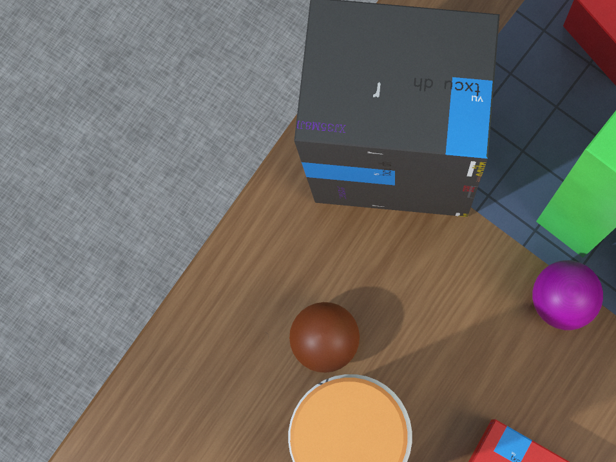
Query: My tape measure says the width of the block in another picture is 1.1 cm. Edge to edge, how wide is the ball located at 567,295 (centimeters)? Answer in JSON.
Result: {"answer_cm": 3.9}
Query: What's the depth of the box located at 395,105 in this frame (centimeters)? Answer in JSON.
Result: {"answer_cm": 55.8}
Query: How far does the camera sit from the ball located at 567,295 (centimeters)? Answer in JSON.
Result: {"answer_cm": 65.5}
